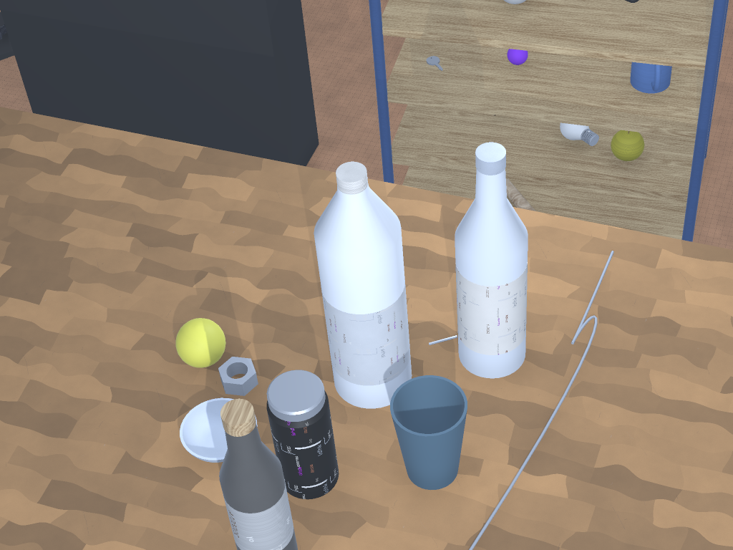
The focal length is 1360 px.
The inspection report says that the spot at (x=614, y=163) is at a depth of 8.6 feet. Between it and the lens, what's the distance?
8.6 feet

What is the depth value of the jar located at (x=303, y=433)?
4.4 feet

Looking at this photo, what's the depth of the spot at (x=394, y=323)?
4.6 feet

